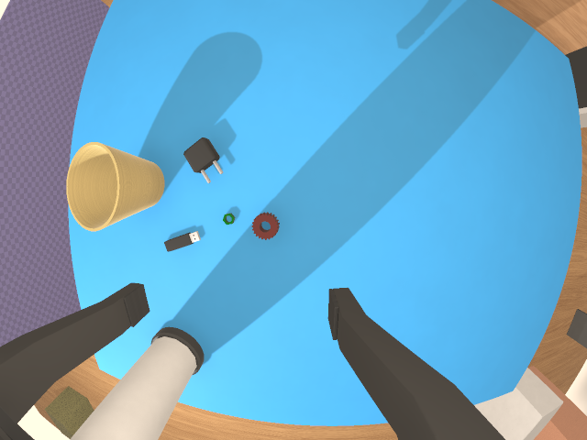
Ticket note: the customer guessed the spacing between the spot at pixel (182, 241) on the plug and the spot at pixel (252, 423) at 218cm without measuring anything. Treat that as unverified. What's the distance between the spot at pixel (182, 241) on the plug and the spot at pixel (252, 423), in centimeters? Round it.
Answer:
About 164cm, straight-line.
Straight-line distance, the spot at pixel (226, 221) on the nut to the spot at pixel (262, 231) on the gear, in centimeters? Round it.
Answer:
Somewhere around 5cm.
